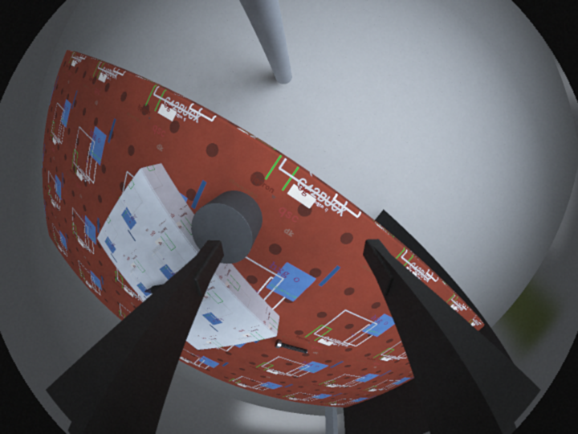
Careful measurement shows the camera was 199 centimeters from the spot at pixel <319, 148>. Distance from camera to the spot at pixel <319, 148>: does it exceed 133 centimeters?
yes
